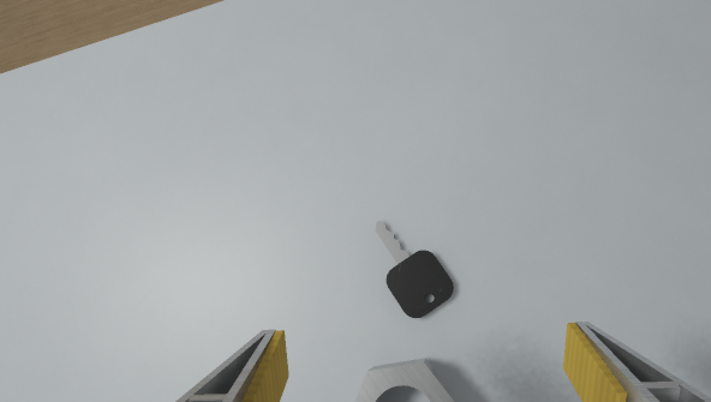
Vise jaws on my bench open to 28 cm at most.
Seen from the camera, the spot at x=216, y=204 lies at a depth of 22.7 cm.
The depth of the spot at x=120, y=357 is 21.6 cm.
